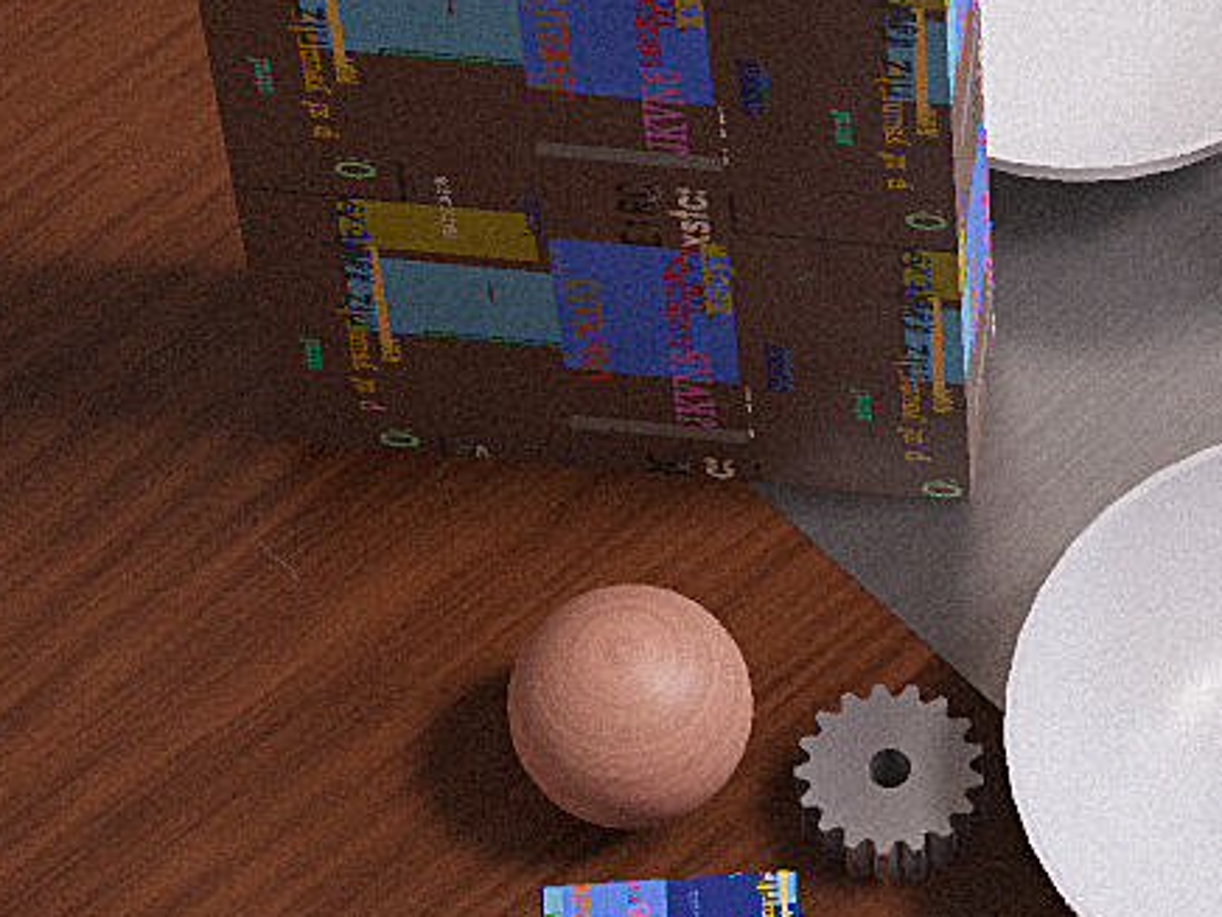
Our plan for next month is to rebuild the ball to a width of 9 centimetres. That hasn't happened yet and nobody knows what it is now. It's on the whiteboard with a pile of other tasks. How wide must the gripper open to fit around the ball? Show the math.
Distance: about 257.9 cm
Opposite edges: (545, 792), (715, 621)
Span in the image = sqrt((715 - 545)^2 + (792 - 621)^2) = 241 px
Focal length: about 9530 px
Actual span = distance * span in the image / focal length = 257.9 * 241 / 9530 = 6.5 cm
